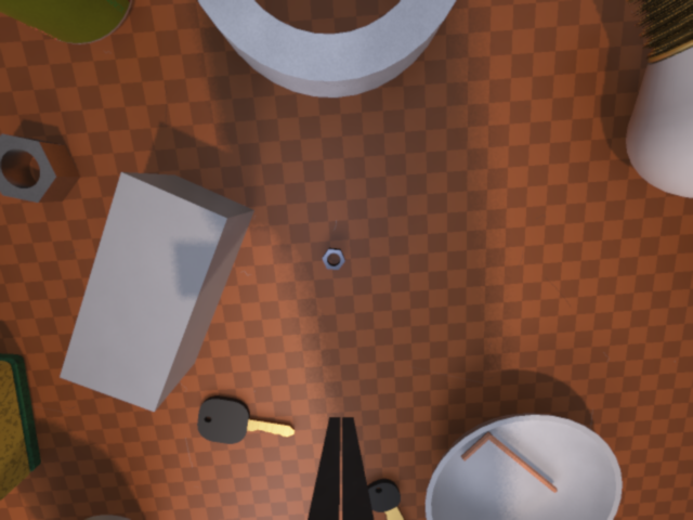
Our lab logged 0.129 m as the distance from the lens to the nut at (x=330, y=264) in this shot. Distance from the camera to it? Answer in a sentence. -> The camera is 0.129 m from the nut at (x=330, y=264).
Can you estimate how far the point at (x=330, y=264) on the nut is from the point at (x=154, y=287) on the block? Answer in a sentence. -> I get 0.059 m.
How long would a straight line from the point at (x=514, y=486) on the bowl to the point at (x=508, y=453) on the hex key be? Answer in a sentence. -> I get 0.023 m.
